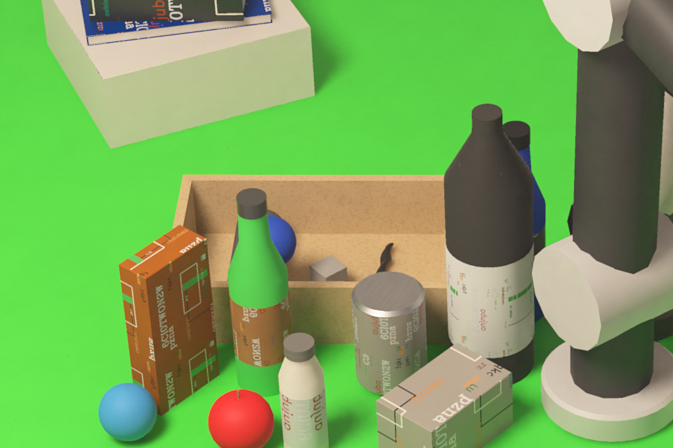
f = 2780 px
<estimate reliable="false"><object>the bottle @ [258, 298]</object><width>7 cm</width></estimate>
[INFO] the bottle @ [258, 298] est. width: 6 cm
